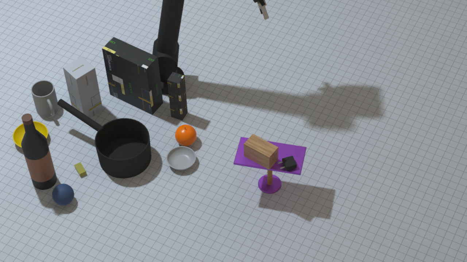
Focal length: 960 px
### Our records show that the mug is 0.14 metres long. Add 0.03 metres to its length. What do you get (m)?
0.17 metres.

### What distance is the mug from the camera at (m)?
3.58 metres.

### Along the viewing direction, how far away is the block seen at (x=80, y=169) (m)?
3.47 metres.

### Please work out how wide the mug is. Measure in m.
0.08 metres.

